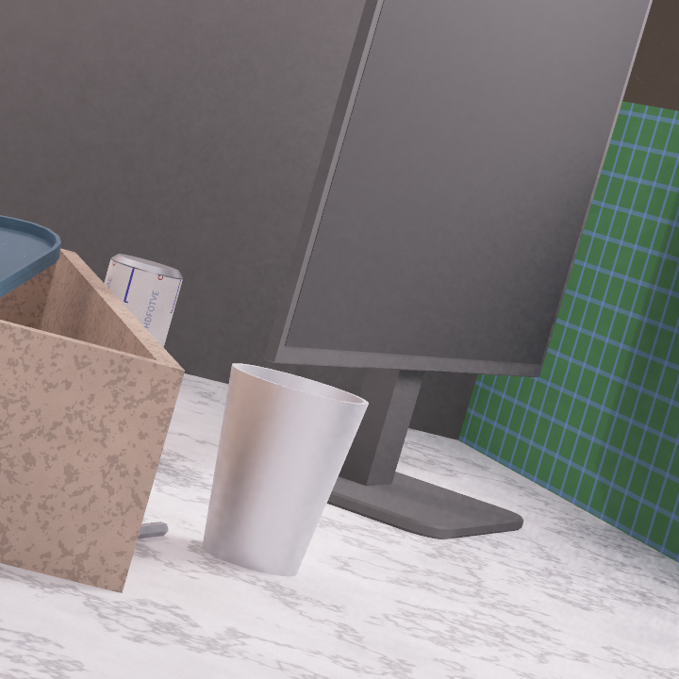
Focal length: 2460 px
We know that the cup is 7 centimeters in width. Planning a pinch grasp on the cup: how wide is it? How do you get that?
Physical size ≈ 7.0 cm, as given
There's nothing to calculate: the width is 7.0 cm.
